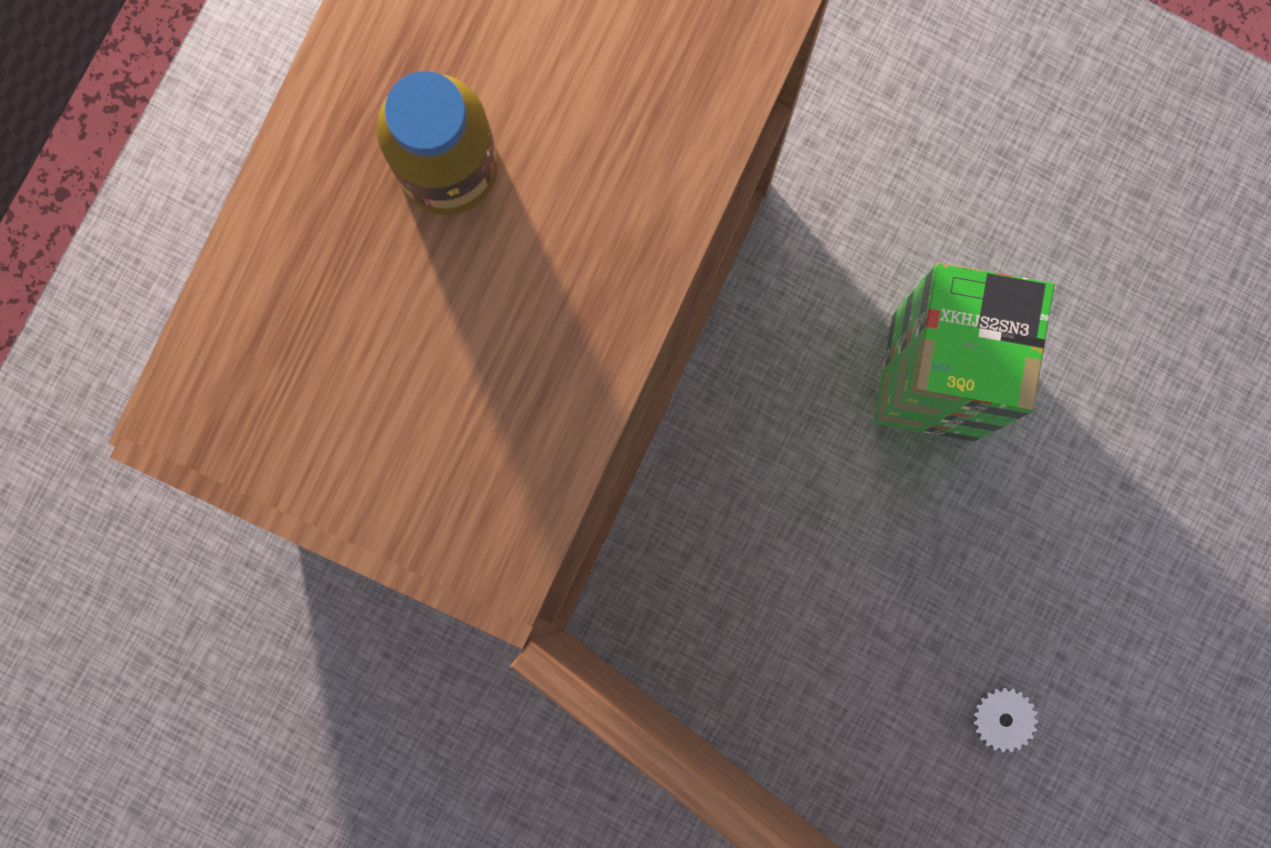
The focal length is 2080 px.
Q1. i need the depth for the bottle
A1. Roughly 786 millimeters from the viewpoint.

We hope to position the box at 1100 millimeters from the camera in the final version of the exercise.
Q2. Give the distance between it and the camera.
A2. It's 1143 millimeters away.

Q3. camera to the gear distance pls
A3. The camera is 1312 millimeters from the gear.

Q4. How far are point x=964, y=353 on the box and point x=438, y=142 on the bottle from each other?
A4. Straight line: 445 millimeters.

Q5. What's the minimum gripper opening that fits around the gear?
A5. About 39 millimeters across.

